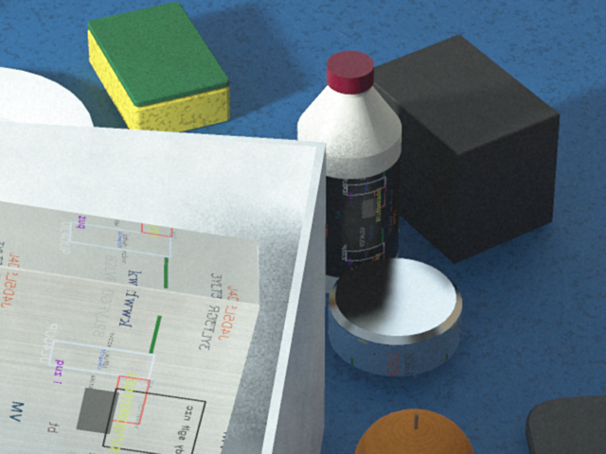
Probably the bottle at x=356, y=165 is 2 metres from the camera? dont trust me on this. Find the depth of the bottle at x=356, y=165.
About 1.7 metres

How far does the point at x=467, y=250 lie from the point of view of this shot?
About 1.8 metres

